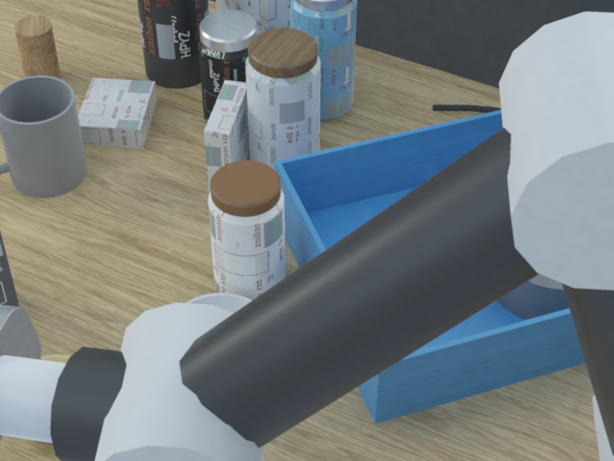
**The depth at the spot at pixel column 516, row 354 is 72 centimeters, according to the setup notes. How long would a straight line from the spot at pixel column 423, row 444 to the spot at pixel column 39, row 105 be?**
39.2 centimeters

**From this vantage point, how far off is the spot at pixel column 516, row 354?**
72 centimeters

